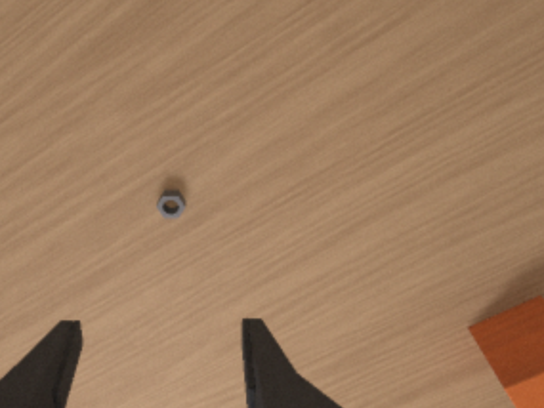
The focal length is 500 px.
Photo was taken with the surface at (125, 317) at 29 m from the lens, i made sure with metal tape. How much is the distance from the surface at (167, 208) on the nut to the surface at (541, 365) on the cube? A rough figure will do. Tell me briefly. Roughly 20 centimetres.
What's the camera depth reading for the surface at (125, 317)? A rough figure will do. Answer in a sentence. It looks closer to 29 centimetres, so I'd double-check that 29 m.
